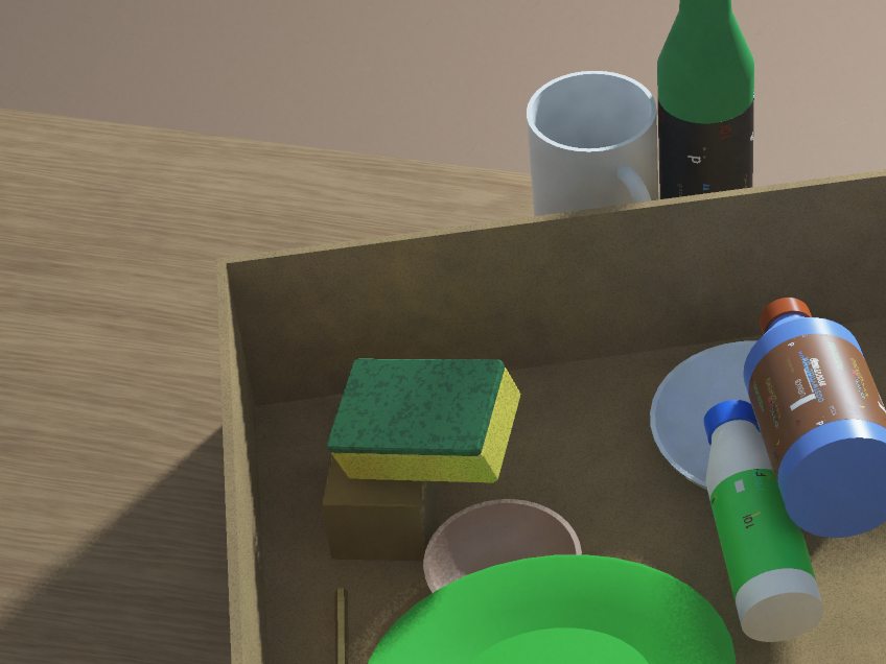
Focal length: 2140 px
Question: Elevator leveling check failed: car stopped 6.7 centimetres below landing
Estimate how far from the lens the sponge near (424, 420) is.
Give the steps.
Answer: Real size ≈ 6.6 cm
Edges: (421, 480), (424, 359)
Apparent size = √((424 − 421)² + (480 − 359)²) = 121 px
Depth = focal length × real size ÷ apparent size = 2140 × 6.6 ÷ 121 = 116.7 cm
